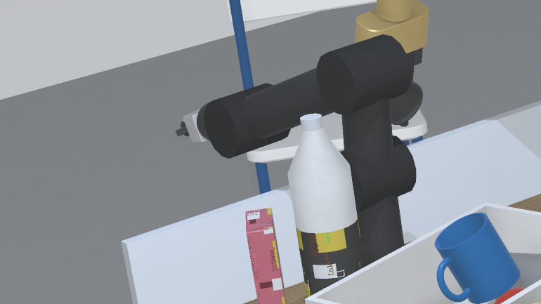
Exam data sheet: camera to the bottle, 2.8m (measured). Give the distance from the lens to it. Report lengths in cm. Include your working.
Depth ~ 280.0 cm, as given
No estimate is needed, so the answer is 280.0 cm.
